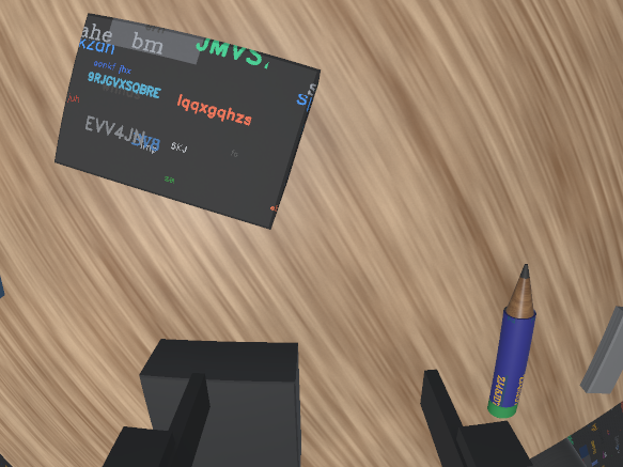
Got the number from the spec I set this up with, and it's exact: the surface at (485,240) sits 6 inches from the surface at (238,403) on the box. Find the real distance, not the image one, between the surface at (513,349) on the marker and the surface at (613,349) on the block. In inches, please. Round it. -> About 3 inches.
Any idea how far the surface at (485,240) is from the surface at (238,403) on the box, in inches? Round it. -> 6 inches.
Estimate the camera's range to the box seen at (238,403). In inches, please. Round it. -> About 8 inches.
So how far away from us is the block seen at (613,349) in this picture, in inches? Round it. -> About 9 inches.
